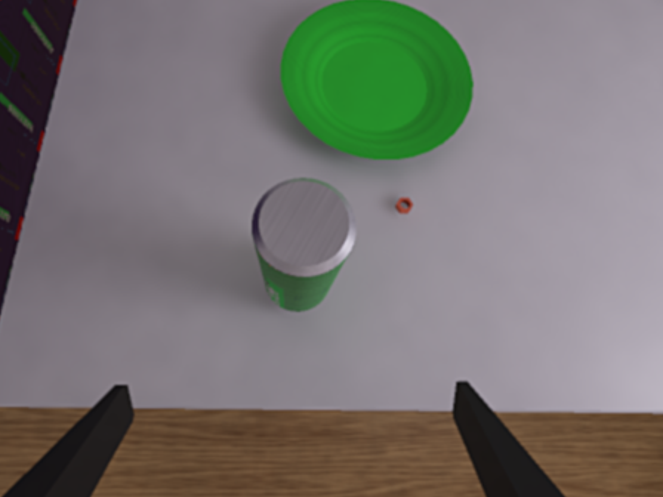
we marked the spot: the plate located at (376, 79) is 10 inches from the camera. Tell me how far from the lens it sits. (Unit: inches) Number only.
10
